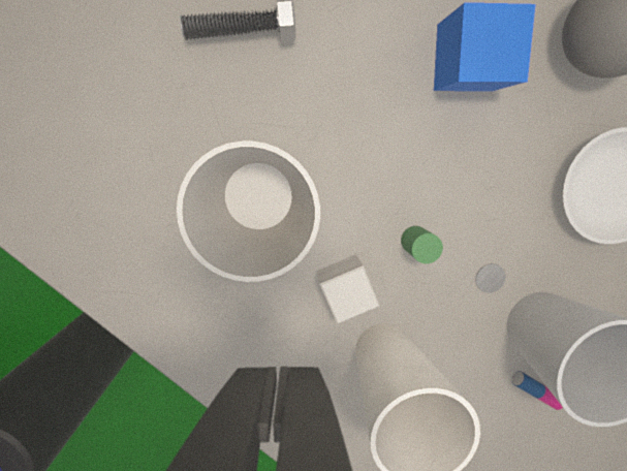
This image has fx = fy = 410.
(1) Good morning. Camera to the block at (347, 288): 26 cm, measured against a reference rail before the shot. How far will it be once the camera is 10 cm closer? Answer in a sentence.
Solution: Going by the figure you gave, it's 16 cm.
